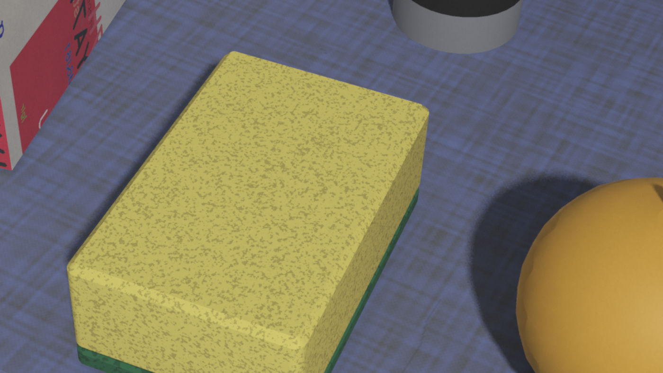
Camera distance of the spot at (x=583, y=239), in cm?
Relative to the camera, the spot at (x=583, y=239) sits at a depth of 30.6 centimeters.
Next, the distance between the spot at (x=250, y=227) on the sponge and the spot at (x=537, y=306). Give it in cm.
As the crow flies, the spot at (x=250, y=227) on the sponge to the spot at (x=537, y=306) is 7.2 centimeters.
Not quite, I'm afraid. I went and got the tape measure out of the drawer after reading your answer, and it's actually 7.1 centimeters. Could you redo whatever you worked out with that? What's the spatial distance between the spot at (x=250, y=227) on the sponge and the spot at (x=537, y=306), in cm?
The direct distance between the spot at (x=250, y=227) on the sponge and the spot at (x=537, y=306) works out to 7.1 centimeters.
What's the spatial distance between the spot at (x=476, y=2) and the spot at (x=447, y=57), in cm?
In the real scene, the spot at (x=476, y=2) and the spot at (x=447, y=57) are separated by 2.2 centimeters, point to point.
